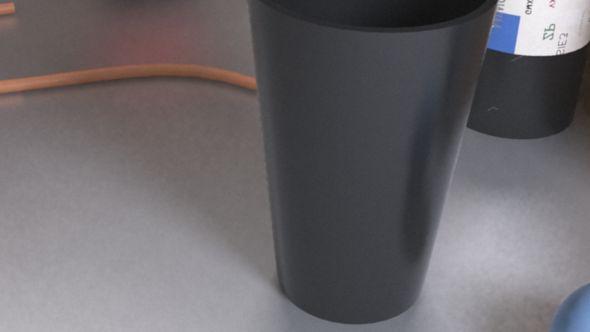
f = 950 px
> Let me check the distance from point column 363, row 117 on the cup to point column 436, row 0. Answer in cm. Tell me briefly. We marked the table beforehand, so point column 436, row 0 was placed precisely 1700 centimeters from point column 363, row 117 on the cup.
1700 centimeters can't be right. It looks like about 6.2 centimeters.
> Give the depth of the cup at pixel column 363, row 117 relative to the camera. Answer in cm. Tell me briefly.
I'd say 25.7 centimeters.
